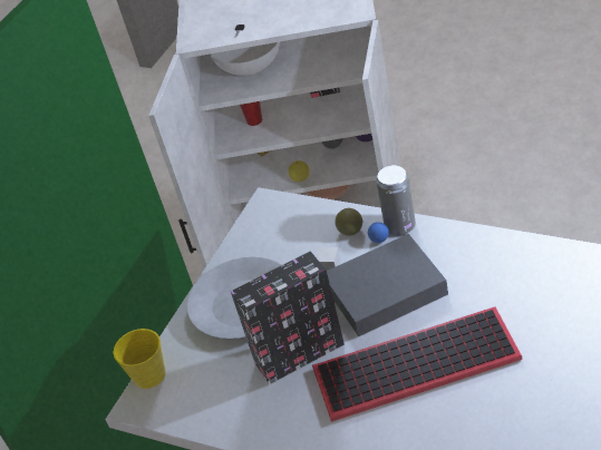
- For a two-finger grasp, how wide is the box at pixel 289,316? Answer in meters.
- Roughly 0.17 m
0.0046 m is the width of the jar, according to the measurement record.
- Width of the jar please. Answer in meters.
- About 0.06 m, going by the photo. Is 0.0046 m a typo?
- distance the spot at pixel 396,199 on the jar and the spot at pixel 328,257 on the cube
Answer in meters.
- Roughly 0.18 m
